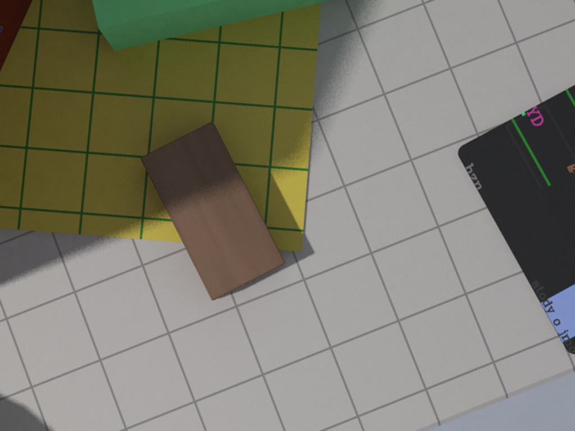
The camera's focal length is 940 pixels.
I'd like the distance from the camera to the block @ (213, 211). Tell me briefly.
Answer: The depth of the block @ (213, 211) is 32.7 centimeters.
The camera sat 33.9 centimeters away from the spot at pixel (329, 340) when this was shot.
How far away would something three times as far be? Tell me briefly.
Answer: Going by the figure you gave, it's 101.7 centimeters.
